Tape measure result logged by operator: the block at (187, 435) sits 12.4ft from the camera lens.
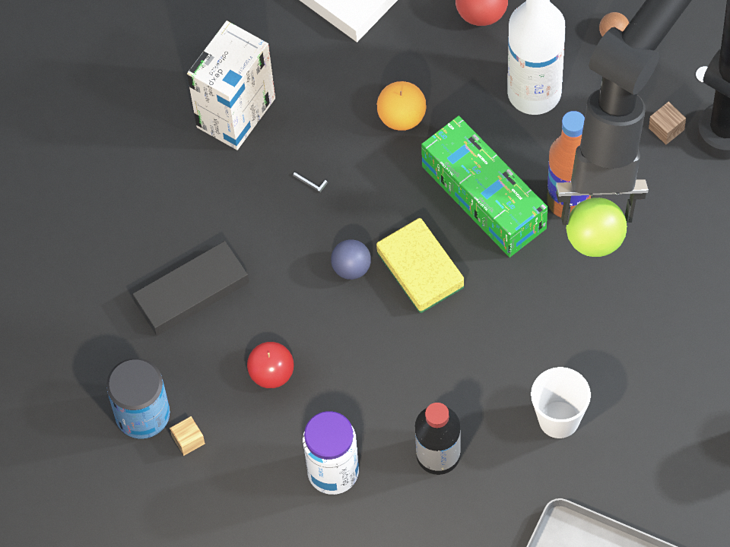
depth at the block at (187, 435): 12.4ft.
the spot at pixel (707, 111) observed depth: 13ft.
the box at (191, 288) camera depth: 12.7ft.
